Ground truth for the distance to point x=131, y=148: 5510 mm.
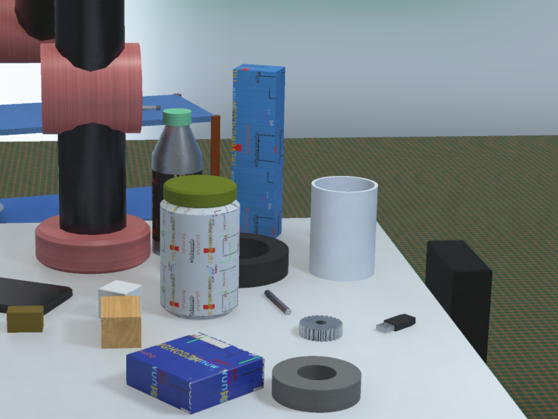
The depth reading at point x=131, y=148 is 5510 mm.
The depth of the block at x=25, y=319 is 1173 mm.
